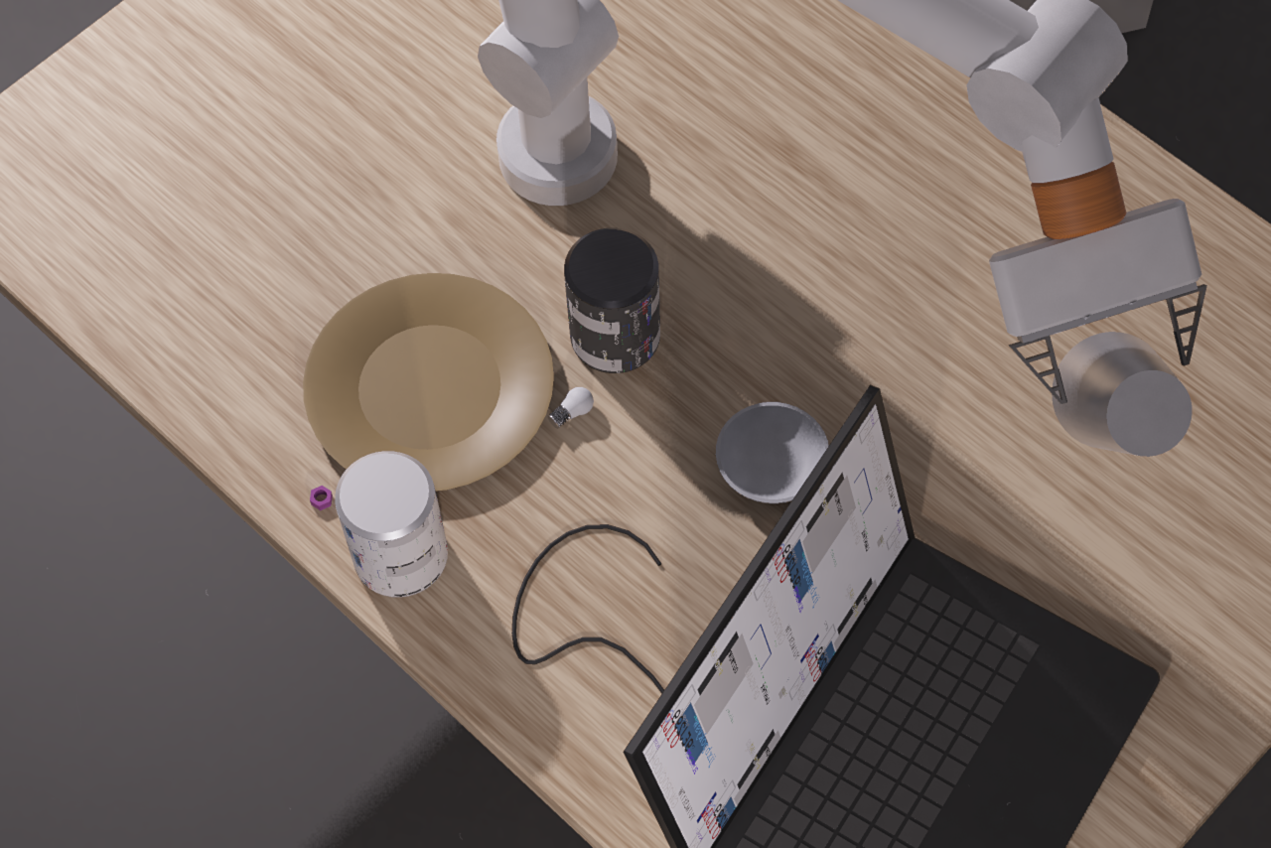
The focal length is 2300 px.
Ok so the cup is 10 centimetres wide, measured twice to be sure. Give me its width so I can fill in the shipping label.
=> 10 centimetres.
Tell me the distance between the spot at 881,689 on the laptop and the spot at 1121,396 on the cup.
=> About 29 centimetres.
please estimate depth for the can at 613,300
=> About 177 centimetres.
